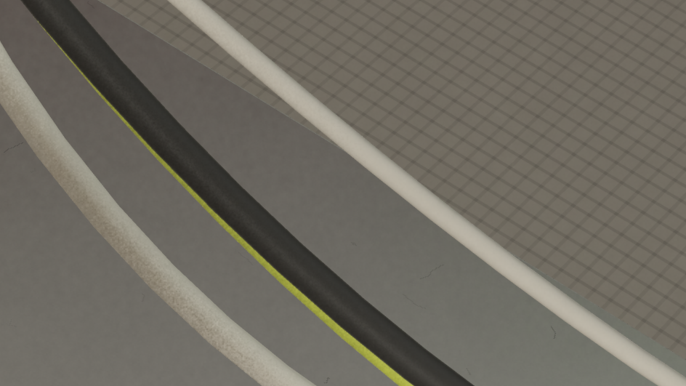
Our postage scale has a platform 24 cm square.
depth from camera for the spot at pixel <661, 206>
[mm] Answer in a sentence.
The depth at the spot at pixel <661, 206> is 2063 mm.
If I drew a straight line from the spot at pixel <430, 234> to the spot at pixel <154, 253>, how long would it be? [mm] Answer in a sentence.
The straight-line distance between the spot at pixel <430, 234> and the spot at pixel <154, 253> is 349 mm.
